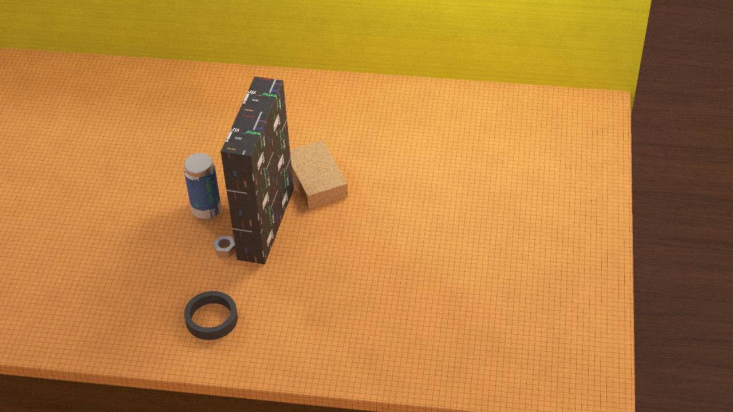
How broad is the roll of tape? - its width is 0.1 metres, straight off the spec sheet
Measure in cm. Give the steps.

Real size ≈ 10.0 cm (from the question)
So the width is 10.0 cm.
